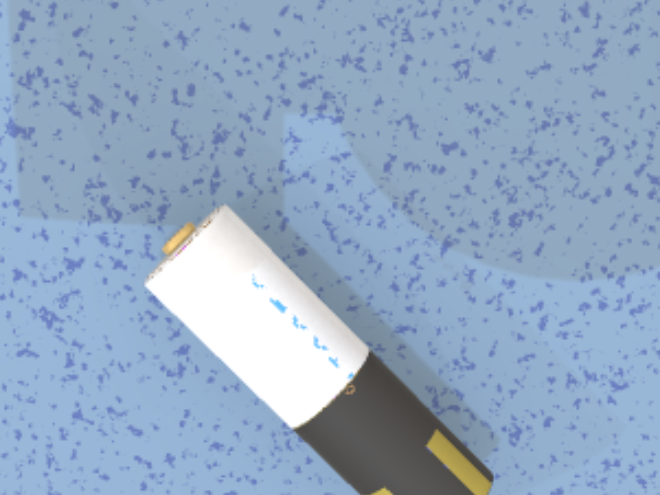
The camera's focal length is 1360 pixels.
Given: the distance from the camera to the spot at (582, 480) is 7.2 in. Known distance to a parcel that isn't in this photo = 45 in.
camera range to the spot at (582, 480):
7.2 in
